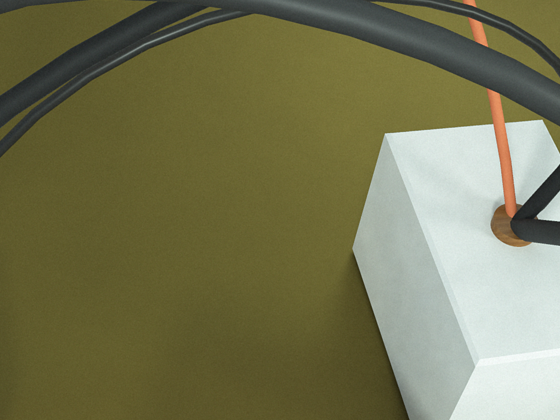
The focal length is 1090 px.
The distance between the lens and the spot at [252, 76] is 65.6 centimetres.
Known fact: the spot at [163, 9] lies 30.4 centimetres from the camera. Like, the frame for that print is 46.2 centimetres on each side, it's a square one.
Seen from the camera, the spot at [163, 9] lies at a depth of 30.4 centimetres.
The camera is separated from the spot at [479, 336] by 44.2 centimetres.
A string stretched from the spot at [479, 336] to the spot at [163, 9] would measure 20.8 centimetres.
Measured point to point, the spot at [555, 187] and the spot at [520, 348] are 7 centimetres apart.
